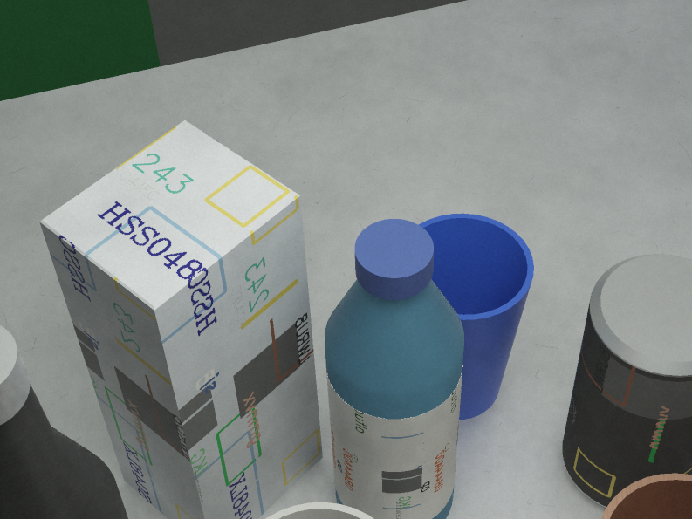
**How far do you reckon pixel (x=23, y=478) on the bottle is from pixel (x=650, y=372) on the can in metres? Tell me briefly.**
0.251 m or so.

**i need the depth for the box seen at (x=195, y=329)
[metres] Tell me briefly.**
Maybe 0.458 m.

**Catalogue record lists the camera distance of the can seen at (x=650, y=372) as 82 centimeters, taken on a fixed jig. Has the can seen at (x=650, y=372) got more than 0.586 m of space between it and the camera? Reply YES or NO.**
YES.

